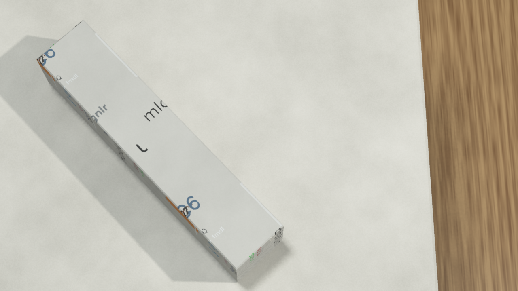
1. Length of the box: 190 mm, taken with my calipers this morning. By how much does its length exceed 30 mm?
160 mm
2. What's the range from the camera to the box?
699 mm
